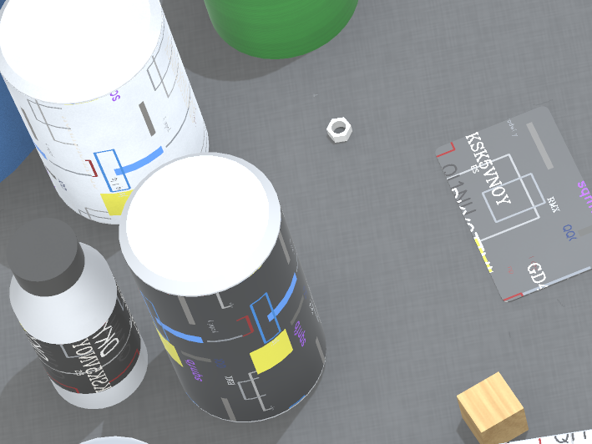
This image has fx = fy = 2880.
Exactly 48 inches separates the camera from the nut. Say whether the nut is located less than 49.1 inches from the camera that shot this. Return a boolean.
true
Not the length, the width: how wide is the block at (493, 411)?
about 0.8 inches
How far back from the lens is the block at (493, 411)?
about 44.2 inches
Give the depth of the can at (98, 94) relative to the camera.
about 44.5 inches
